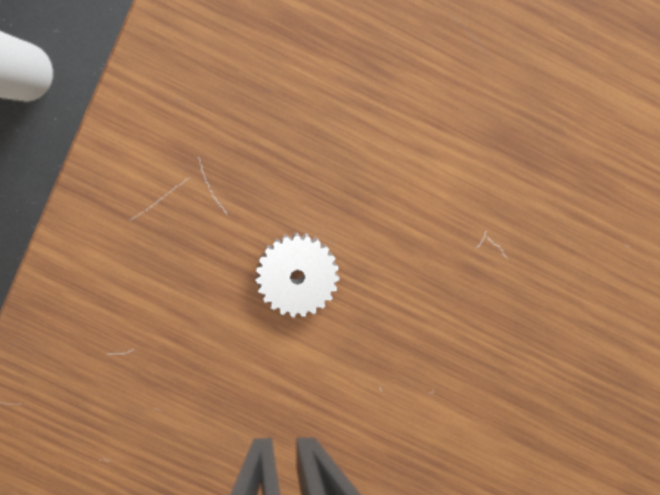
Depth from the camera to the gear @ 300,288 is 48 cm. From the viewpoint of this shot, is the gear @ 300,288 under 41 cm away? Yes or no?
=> no
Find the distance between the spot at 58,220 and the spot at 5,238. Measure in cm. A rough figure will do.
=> 99
